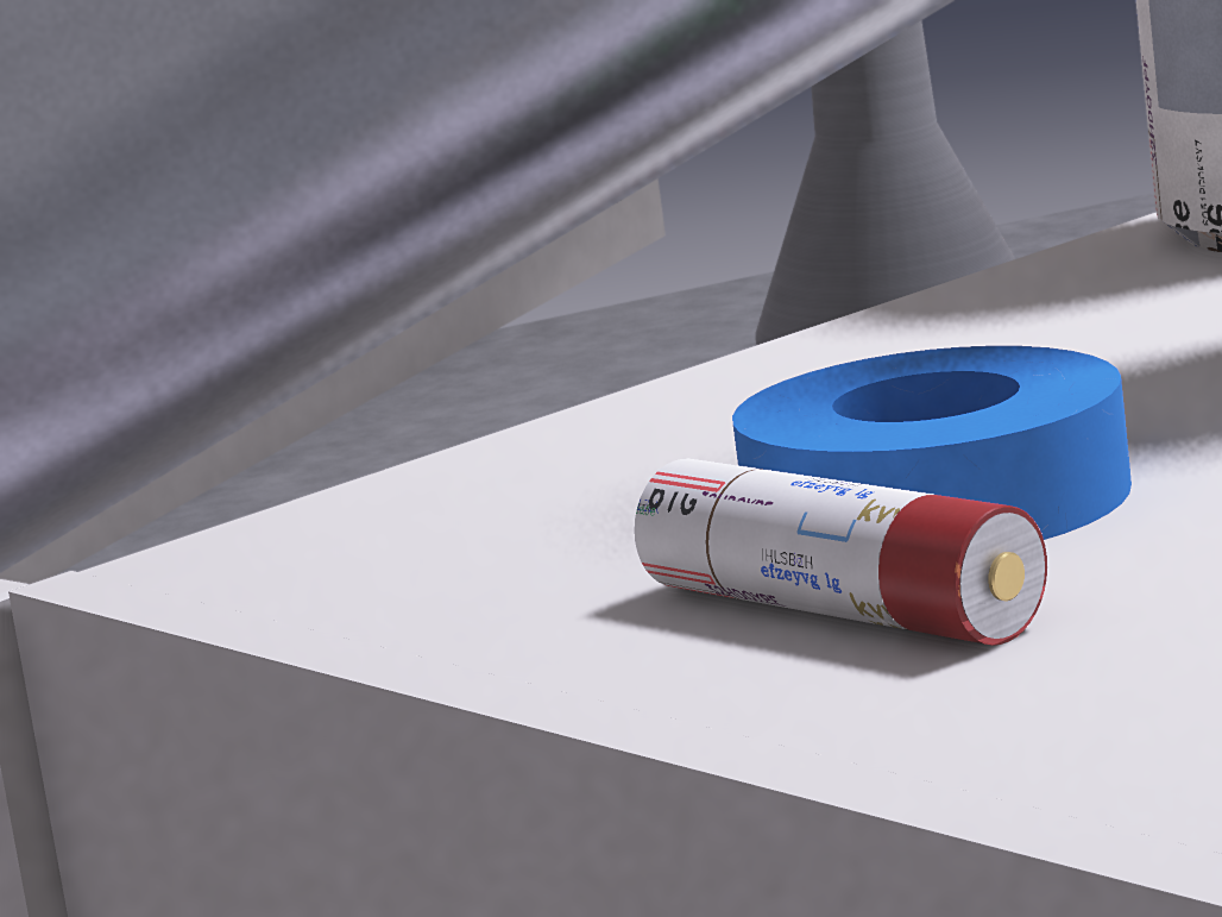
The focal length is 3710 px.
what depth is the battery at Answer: 562 mm
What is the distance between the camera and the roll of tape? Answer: 599 mm
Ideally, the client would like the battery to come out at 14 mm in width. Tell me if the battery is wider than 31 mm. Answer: no
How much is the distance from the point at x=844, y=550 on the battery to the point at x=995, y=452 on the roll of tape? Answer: 46 mm
